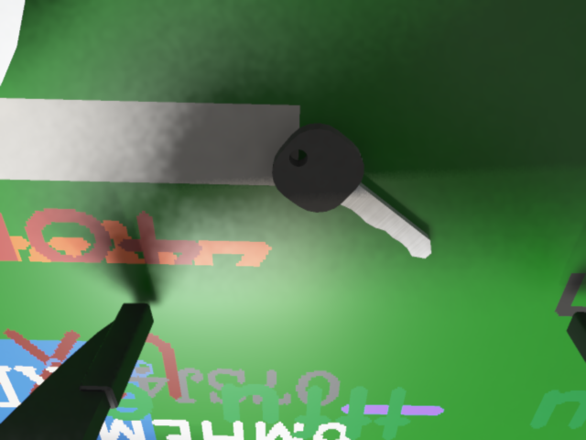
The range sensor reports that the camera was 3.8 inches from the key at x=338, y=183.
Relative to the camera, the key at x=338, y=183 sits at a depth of 3.8 inches.
